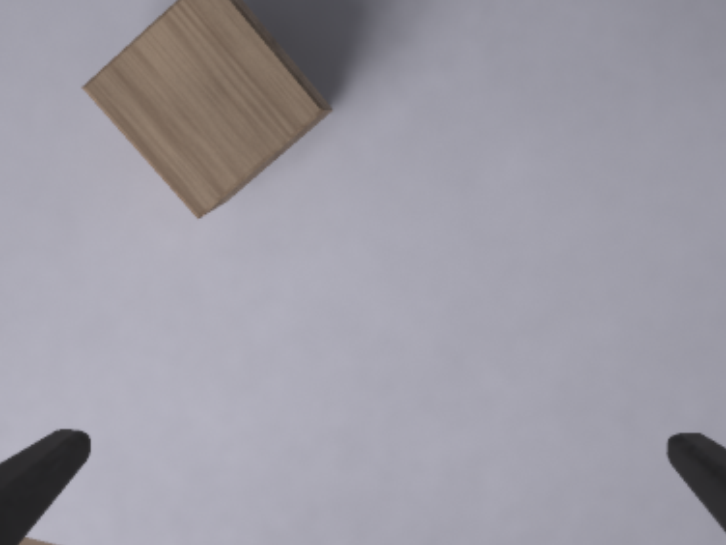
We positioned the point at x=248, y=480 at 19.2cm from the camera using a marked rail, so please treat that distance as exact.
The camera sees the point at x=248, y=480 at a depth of 19.2cm.
